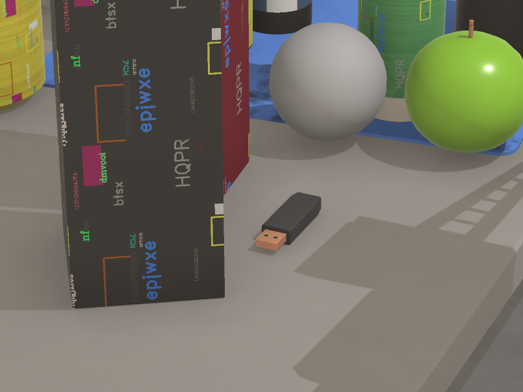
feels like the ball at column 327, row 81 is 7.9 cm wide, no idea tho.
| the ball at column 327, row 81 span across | 6.5 cm |
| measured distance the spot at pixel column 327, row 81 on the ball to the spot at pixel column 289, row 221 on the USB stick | 9.9 cm |
